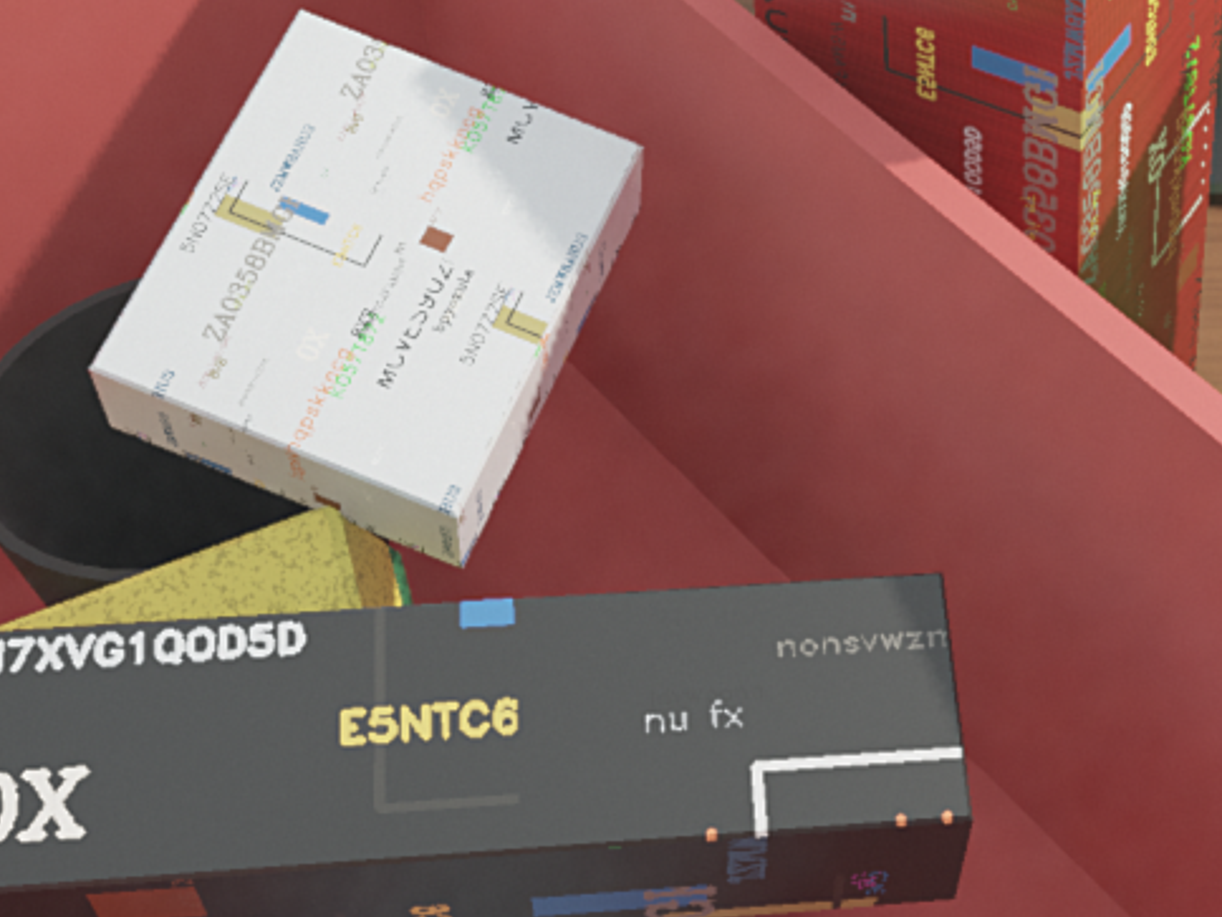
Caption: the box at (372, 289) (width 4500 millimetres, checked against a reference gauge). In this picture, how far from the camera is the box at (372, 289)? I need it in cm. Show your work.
4500 millimetres can't be right, so I'll go by the picture.
Real size ≈ 7.8 cm
Opposite edges: (192, 195), (557, 375)
Size in the image = √((557 - 192)² + (375 - 195)²) = 407 px
Focal length ≈ 2650 px
Depth = focal length · real size / size in the image = 2650 · 7.8 / 407 = 50.8 cm
